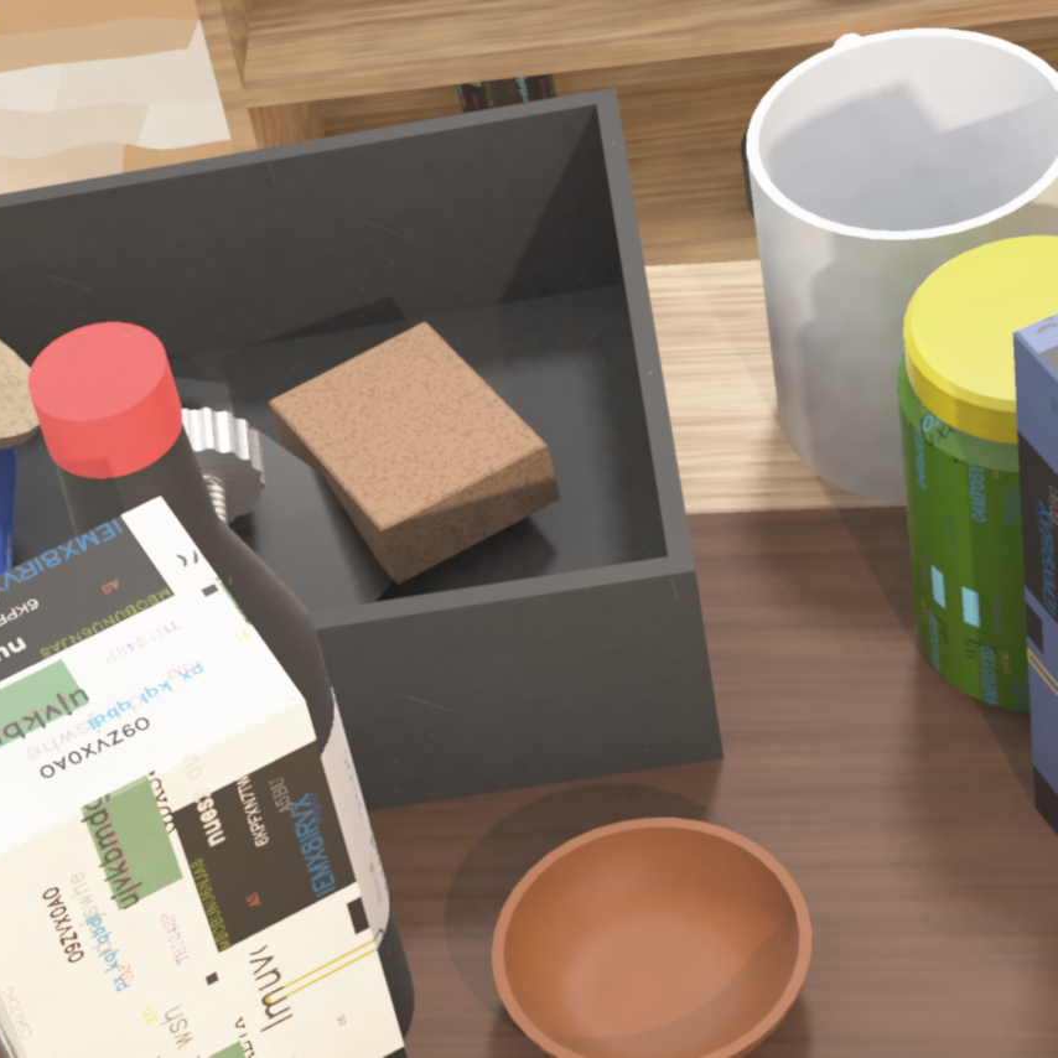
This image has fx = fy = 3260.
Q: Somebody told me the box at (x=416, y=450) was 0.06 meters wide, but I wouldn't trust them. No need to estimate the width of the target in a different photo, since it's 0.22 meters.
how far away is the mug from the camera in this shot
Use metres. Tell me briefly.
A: Around 0.956 meters.
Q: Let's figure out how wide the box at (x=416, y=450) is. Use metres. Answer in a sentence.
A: I'd put it at 0.056 meters.
